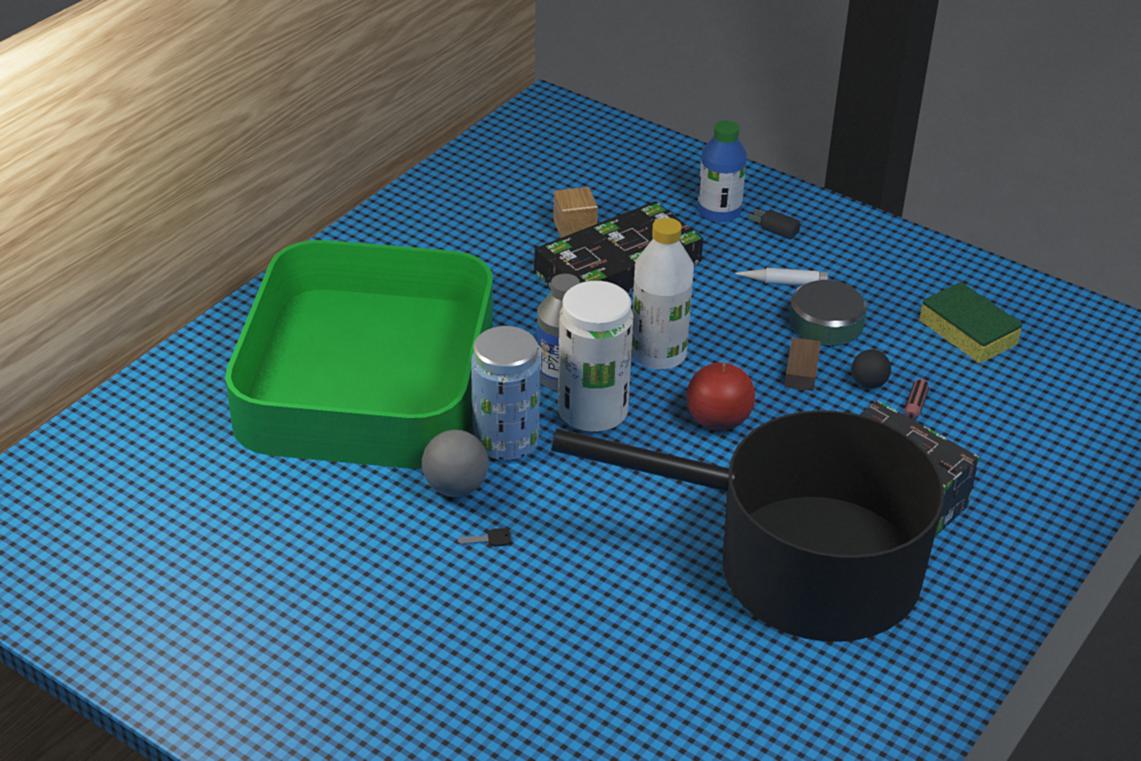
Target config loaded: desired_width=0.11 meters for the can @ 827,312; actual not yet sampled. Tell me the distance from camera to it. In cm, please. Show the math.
Real span: about 8.4 cm
Opposite edges: (790, 308), (865, 317)
Span in pixels = sqrt((865 - 790)^2 + (317 - 308)^2) = 76 px
Focal length: about 1790 px
Depth = focal length * real span / span in pixels = 1790 * 8.4 / 76 = 197.8 cm
